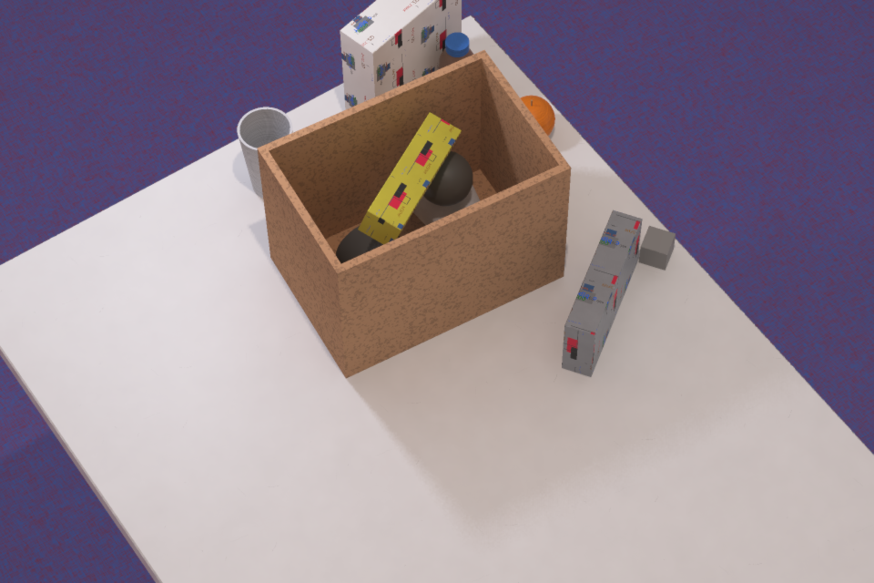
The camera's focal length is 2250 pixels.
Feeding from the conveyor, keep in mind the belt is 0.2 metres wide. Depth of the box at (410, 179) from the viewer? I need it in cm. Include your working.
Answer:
Physical size ~ 4.4 cm
Endpoints: (393, 170), (426, 190)
Size in the image = sqrt((426 - 393)**2 + (190 - 170)**2) = 39 px
Depth = focal length * physical size / size in the image = 2250 * 4.4 / 39 = 253.8 cm
